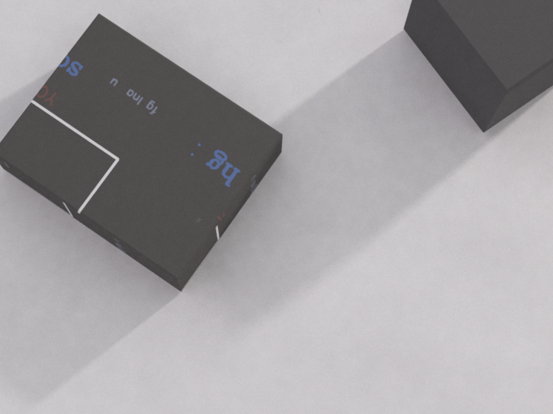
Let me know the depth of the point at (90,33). 50 centimeters.
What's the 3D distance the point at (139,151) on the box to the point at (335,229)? 8 centimeters.
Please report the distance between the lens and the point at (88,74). 50 centimeters.
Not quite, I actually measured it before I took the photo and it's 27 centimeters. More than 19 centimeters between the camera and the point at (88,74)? Yes.
